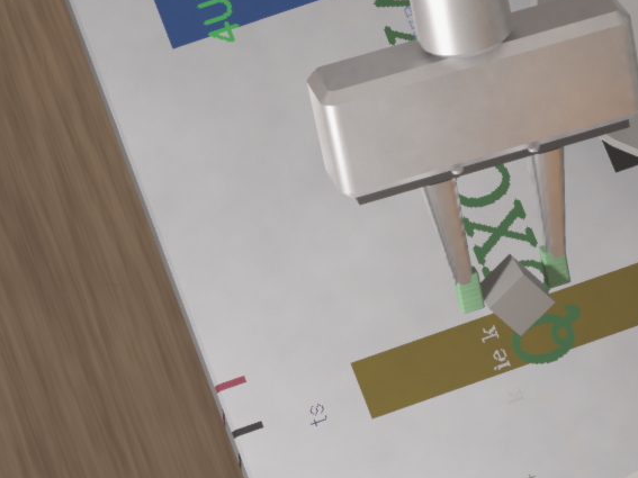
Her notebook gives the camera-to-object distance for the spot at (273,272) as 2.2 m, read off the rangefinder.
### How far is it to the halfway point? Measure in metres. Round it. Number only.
1.1

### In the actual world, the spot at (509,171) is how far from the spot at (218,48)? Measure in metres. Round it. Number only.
0.2

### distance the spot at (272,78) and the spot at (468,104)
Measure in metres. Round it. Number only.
0.5

